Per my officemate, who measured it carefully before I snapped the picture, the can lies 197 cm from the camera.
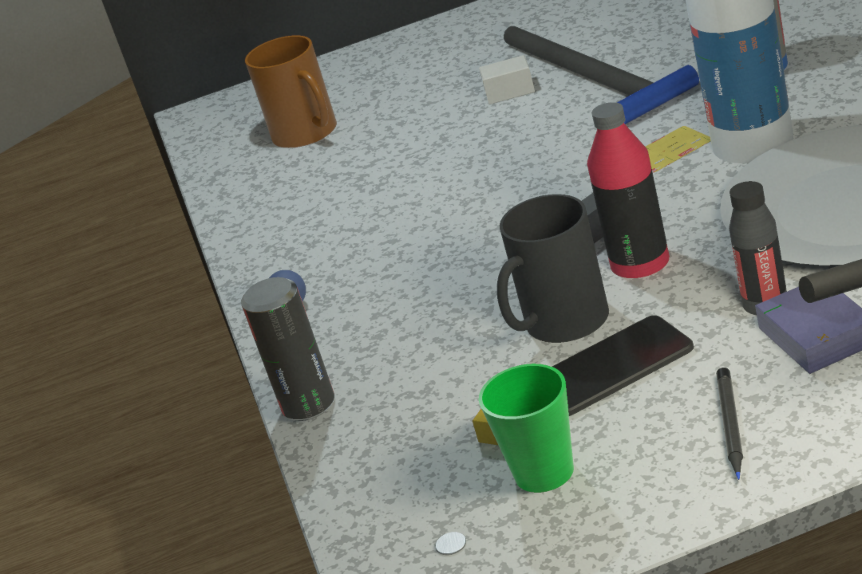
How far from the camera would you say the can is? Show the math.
Distance from the camera ≈ 197.0 cm (given)
So the depth is 197.0 cm.
